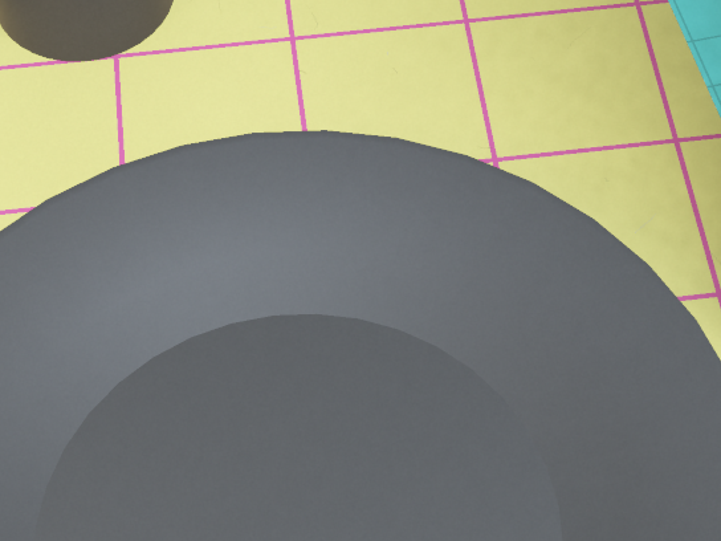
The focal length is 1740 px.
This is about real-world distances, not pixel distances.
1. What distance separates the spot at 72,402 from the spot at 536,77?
18.2 cm.
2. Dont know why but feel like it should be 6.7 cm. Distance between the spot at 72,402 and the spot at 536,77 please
18.2 cm.
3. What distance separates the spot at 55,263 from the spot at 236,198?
5.6 cm.
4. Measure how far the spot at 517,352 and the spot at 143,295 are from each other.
10.9 cm.
